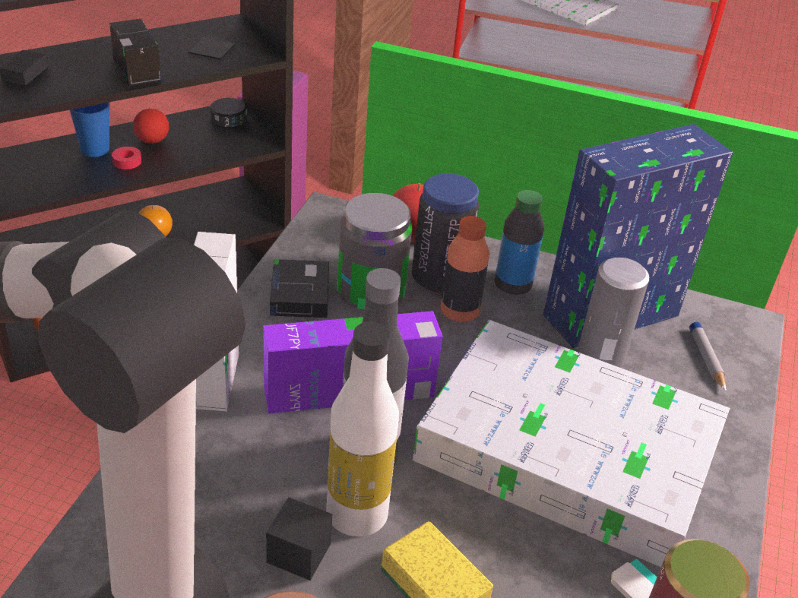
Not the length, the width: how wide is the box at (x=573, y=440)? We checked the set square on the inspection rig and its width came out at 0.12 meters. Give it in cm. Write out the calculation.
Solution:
Depth ~ 100.4 cm
Opposite edges: (439, 393), (701, 489)
Apparent size = sqrt((701 - 439)**2 + (489 - 393)**2) = 279 px
Focal length ~ 1020 px
Actual size = depth * apparent size / focal length = 100.4 * 279 / 1020 = 27.5 cm
